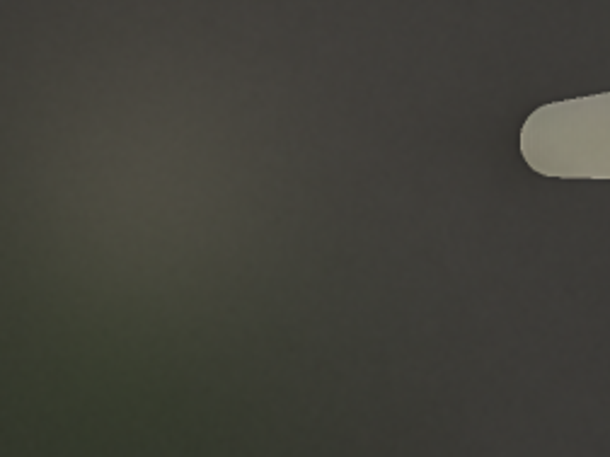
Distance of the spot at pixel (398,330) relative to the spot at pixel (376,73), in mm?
316
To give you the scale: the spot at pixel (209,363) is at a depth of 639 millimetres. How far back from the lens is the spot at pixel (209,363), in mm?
639
